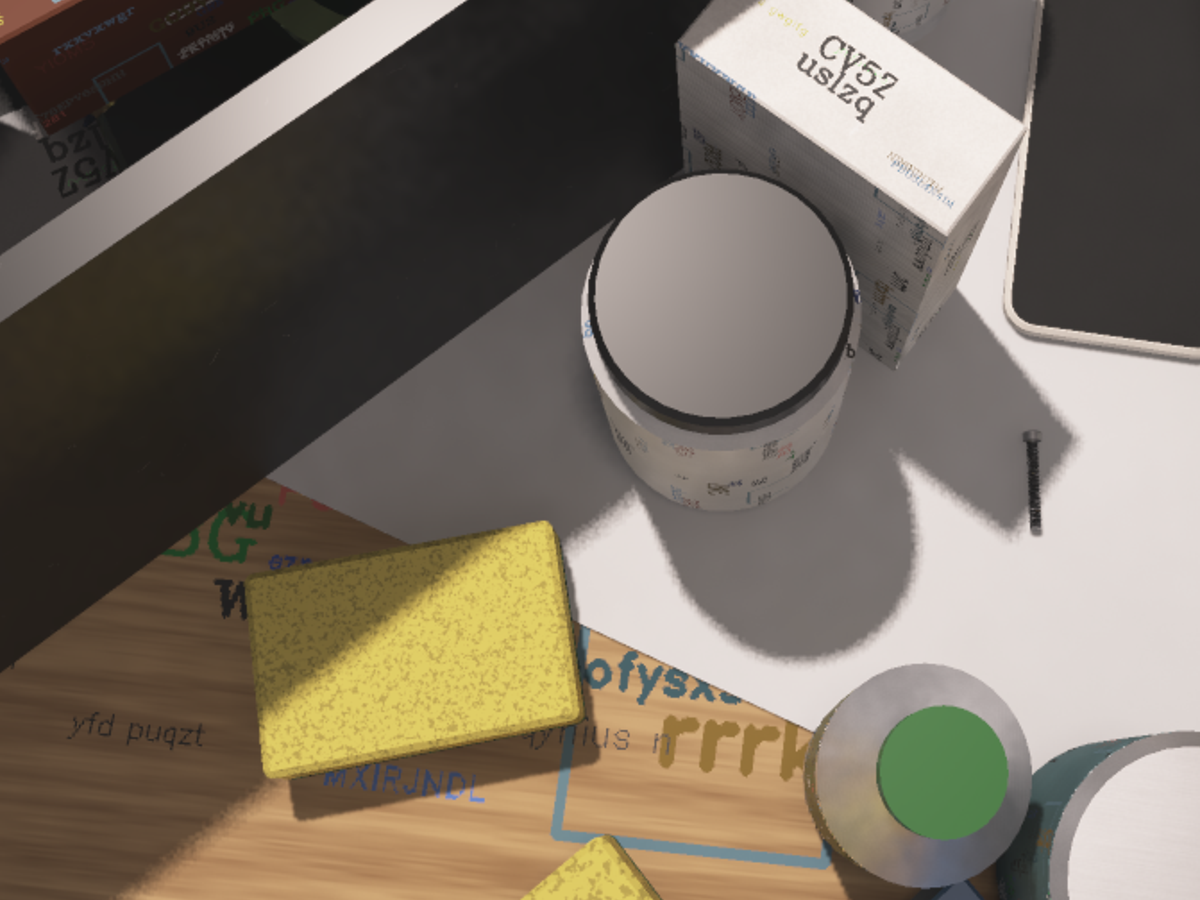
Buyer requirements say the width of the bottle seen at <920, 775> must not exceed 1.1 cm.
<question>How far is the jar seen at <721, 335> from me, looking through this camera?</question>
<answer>48.9 cm.</answer>
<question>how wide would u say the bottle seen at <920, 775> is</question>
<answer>5.6 cm.</answer>
